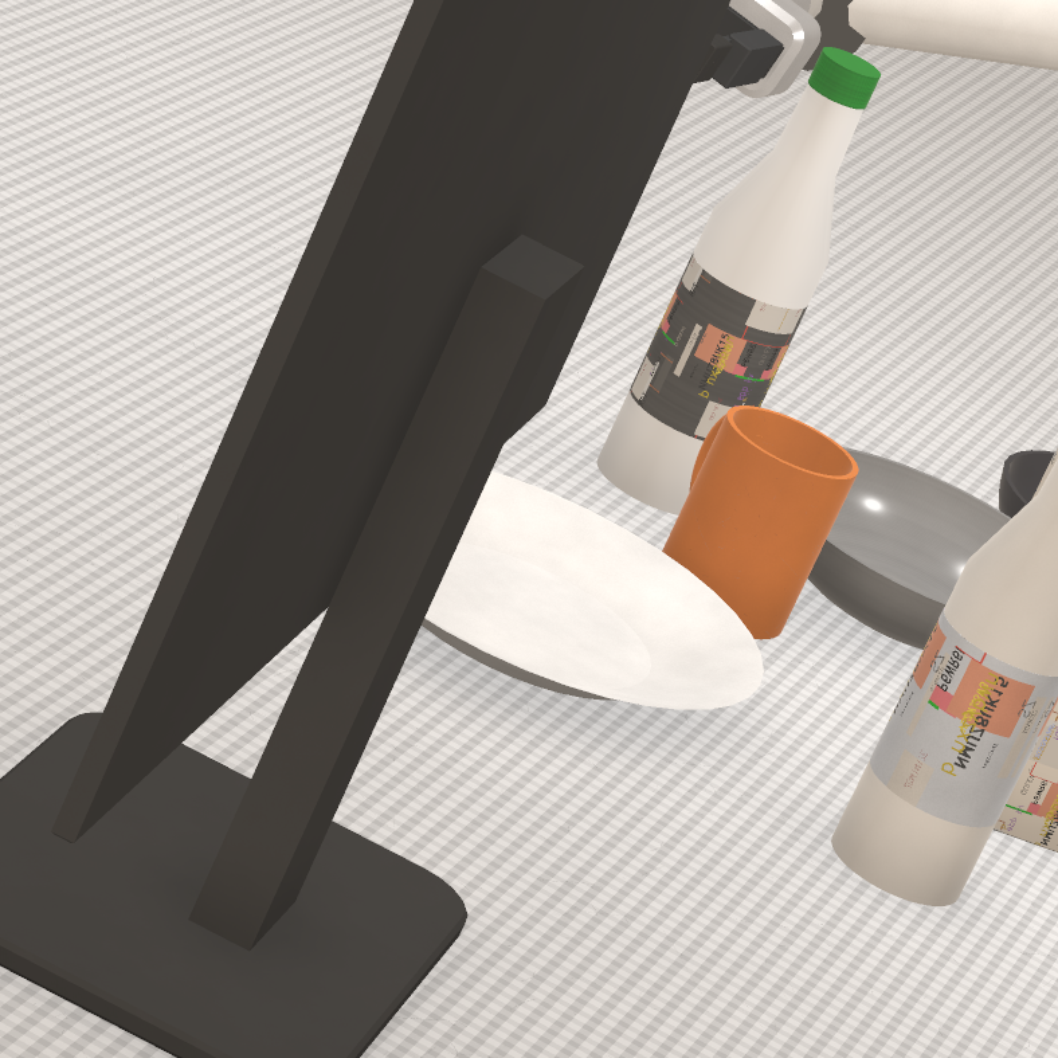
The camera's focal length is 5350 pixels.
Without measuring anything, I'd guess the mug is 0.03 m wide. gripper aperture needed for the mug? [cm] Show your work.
Depth ≈ 243.9 cm
Edges: (690, 488), (819, 550)
Span in the image = √((819 − 690)² + (550 − 488)²) = 143 px
True span = depth × span in the image / focal length = 243.9 × 143 / 5350 = 6.5 cm
